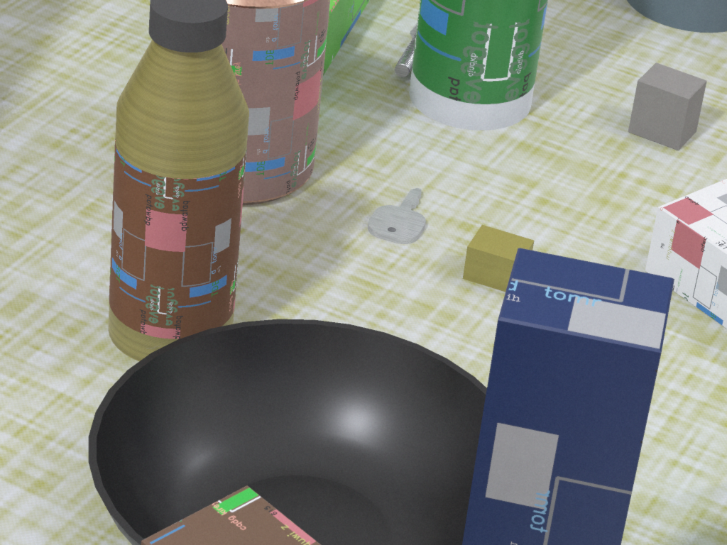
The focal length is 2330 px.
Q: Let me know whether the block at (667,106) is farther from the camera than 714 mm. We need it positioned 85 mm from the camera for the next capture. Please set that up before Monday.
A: Yep
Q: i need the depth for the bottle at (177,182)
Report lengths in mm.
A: 914
